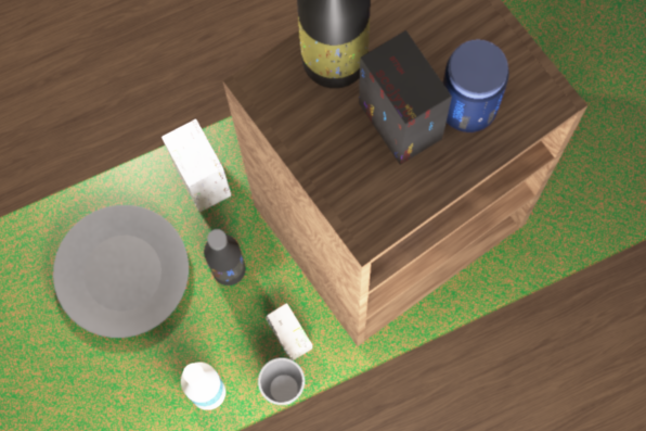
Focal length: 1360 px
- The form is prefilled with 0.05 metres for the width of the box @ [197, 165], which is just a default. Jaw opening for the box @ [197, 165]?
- About 0.07 metres.
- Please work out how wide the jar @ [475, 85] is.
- About 0.07 metres.
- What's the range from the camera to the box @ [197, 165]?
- About 2.26 metres.
